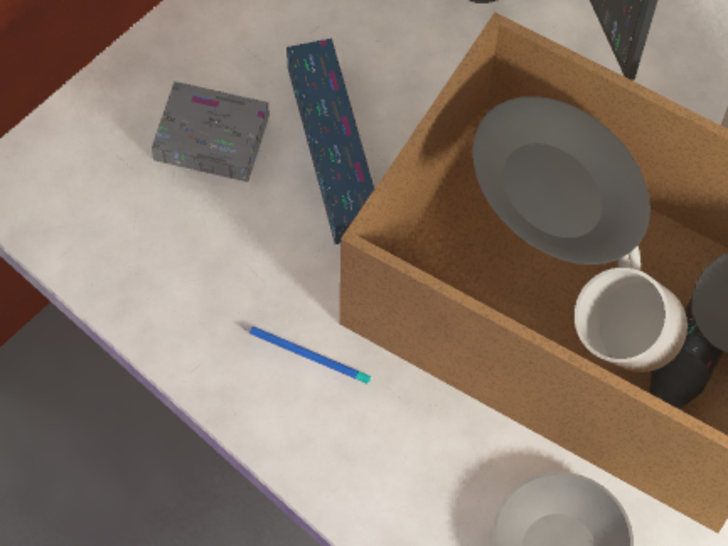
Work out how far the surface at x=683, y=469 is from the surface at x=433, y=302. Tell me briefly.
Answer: Around 0.25 m.
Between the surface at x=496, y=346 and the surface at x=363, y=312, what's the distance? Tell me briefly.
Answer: About 0.15 m.
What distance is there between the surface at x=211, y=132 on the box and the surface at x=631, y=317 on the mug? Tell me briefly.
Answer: Around 0.42 m.
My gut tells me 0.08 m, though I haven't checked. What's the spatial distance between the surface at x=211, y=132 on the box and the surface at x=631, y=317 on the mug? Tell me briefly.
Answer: Around 0.42 m.
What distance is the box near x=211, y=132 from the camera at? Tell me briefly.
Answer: Maybe 1.71 m.
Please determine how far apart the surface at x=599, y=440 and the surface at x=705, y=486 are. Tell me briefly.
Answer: That's roughly 0.1 m.
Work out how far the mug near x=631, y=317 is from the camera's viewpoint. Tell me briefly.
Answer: Roughly 1.61 m from the viewpoint.
